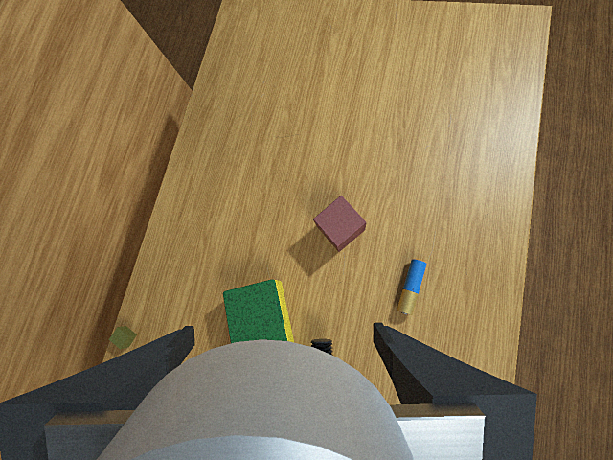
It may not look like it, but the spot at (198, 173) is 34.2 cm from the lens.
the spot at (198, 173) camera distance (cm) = 34.2
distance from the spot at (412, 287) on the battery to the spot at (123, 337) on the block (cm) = 28.6
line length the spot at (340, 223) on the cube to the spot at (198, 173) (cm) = 17.9
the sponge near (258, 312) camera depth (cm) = 26.8
